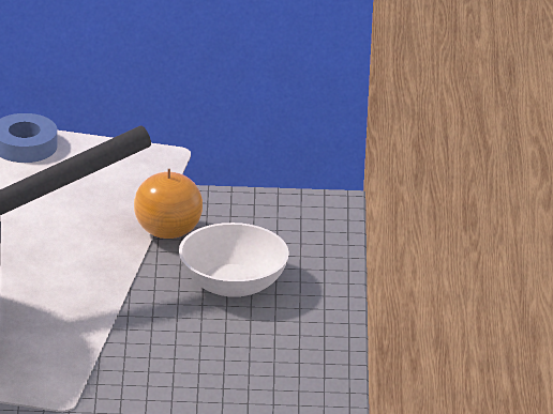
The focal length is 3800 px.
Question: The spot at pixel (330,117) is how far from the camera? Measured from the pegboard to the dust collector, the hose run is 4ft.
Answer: The camera sees the spot at pixel (330,117) at a depth of 14ft.

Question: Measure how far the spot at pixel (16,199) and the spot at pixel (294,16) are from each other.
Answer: A straight line from the spot at pixel (16,199) to the spot at pixel (294,16) would be 2ft long.

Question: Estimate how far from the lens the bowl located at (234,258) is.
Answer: The camera sees the bowl located at (234,258) at a depth of 12ft.

